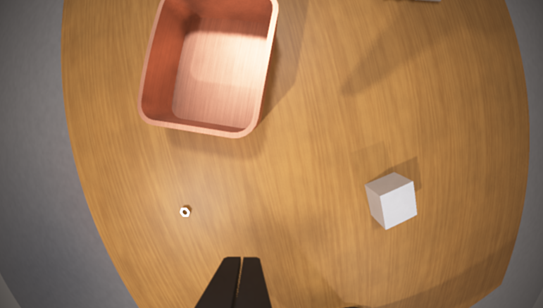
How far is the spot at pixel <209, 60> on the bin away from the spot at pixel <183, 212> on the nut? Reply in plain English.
Measured point to point, the spot at pixel <209, 60> on the bin and the spot at pixel <183, 212> on the nut are 159 millimetres apart.
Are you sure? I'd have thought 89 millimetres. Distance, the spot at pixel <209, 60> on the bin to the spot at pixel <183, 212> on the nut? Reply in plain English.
Going straight from the spot at pixel <209, 60> on the bin to the spot at pixel <183, 212> on the nut covers 159 millimetres.
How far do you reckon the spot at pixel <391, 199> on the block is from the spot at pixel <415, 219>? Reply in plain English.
The spot at pixel <391, 199> on the block and the spot at pixel <415, 219> are 88 millimetres apart.
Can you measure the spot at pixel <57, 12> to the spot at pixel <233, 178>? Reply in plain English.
From the spot at pixel <57, 12> to the spot at pixel <233, 178> it is 1881 millimetres.
